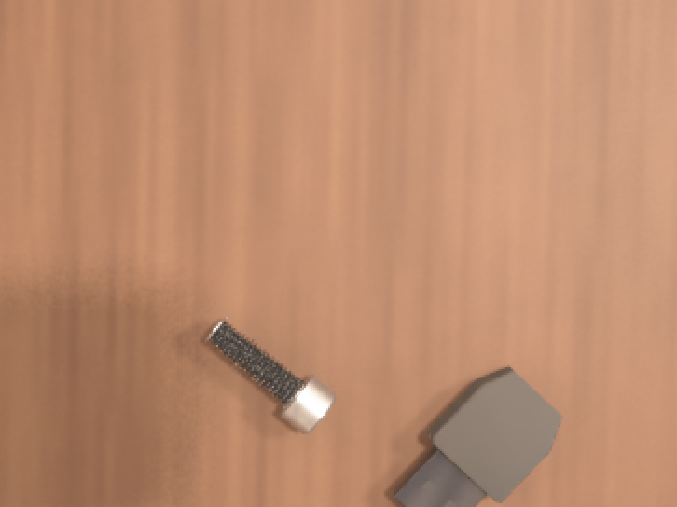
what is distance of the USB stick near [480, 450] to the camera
About 17.8cm
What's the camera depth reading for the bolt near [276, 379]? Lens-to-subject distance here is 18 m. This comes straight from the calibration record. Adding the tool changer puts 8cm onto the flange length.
That 18 m doesn't fit this picture. I'd estimate 17.8cm.
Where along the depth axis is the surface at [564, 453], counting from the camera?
About 18.6cm
